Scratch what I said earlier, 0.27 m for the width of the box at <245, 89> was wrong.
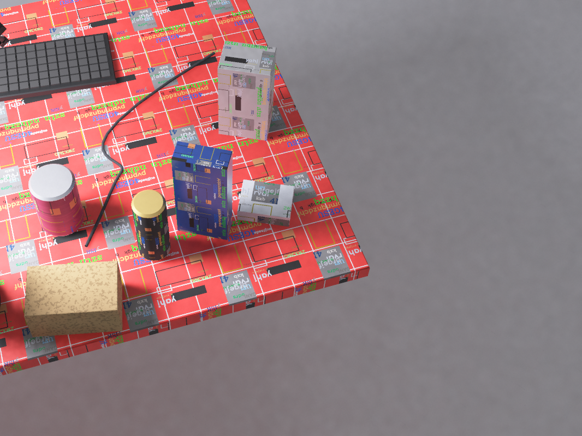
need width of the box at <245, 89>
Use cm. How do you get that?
Depth: about 147.1 cm
Edge pixels: (218, 88), (273, 92)
Size in pixels = sqrt((273 - 218)^2 + (92 - 88)^2) = 55 px
Focal length: about 870 px
True size = depth * size in pixels / focal length = 147.1 * 55 / 870 = 9.3 cm
